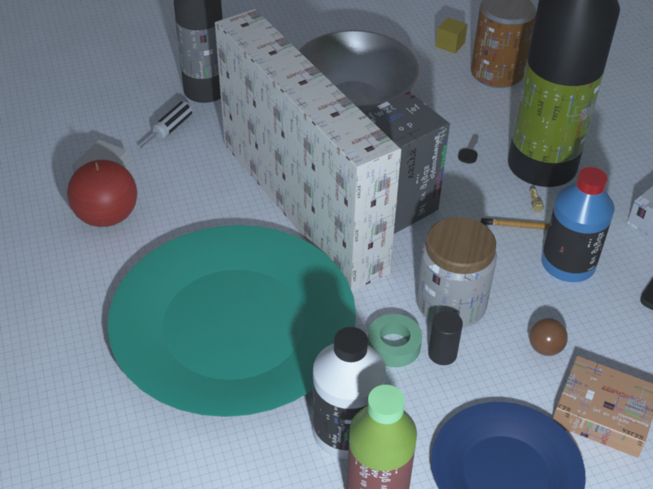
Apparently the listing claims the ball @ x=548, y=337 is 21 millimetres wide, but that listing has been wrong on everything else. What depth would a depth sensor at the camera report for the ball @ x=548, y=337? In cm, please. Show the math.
Actual span ≈ 3.9 cm
Edge pixels: (529, 336), (567, 336)
Span in the image = 567 - 529 = 38 px
Focal length ≈ 980 px
Distance = focal length · actual span / span in the image = 980 · 3.9 / 38 = 100.6 cm
